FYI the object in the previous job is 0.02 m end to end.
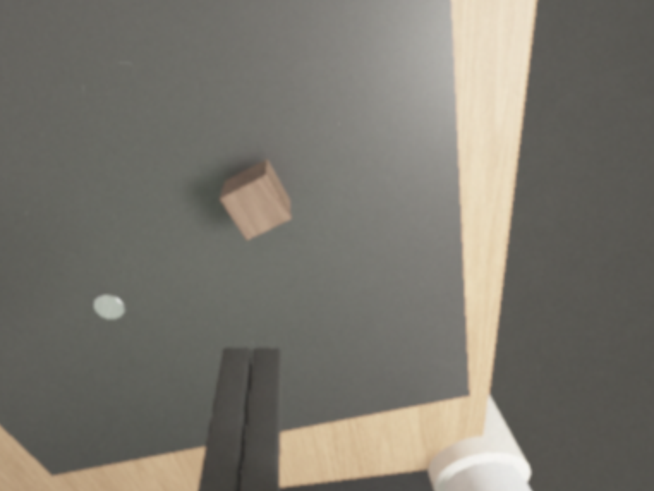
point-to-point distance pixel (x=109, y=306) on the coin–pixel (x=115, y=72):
0.15 m.
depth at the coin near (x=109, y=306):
0.28 m.
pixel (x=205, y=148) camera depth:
0.23 m.
